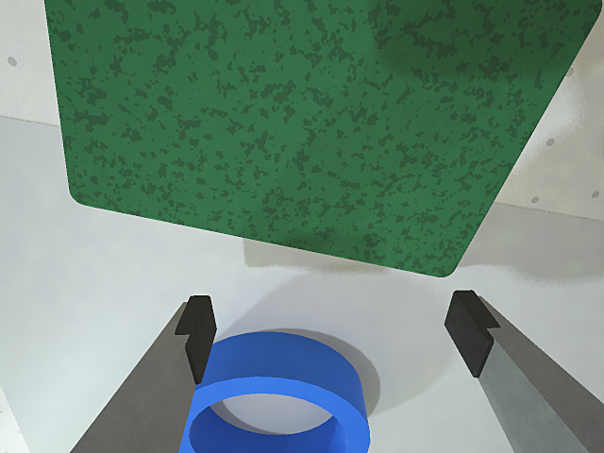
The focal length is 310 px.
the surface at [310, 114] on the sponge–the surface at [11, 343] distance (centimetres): 18.9
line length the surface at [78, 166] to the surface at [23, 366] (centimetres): 15.8
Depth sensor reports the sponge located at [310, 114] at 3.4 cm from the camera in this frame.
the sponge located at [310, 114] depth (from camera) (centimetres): 3.4
